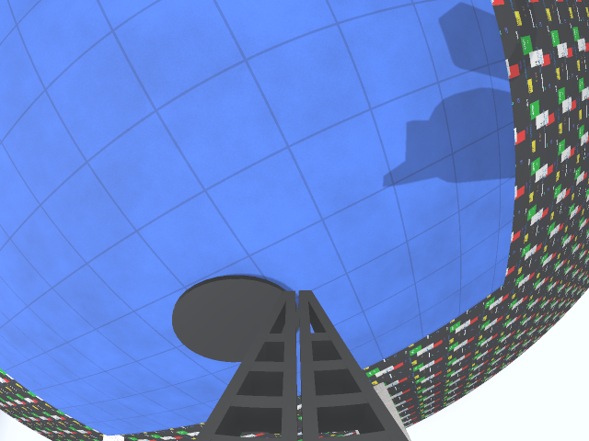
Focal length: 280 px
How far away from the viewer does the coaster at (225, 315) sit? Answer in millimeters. 183mm.
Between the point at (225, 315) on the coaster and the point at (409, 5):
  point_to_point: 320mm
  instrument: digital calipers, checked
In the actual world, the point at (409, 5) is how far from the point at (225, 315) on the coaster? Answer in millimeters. 320mm.
